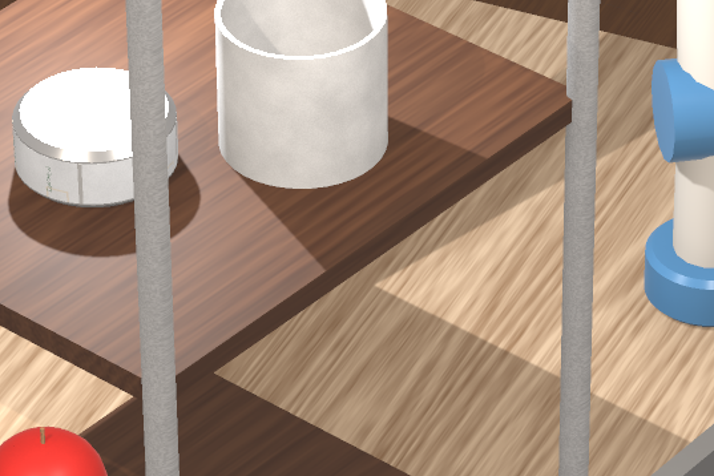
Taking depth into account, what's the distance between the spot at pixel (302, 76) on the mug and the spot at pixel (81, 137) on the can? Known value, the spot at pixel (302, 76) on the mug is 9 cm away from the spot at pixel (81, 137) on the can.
9 cm
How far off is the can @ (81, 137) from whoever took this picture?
194 cm
